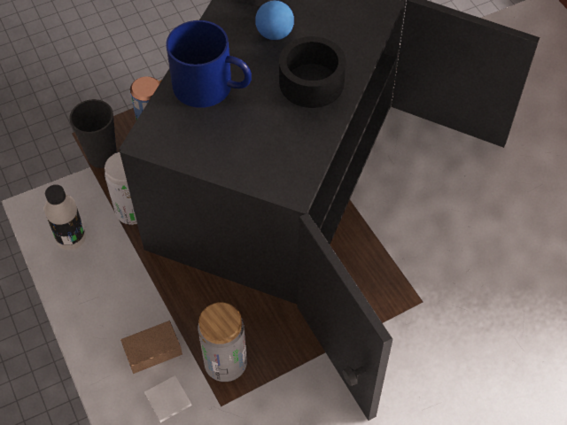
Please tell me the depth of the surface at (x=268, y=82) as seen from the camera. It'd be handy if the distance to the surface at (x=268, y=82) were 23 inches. 55.6 inches.
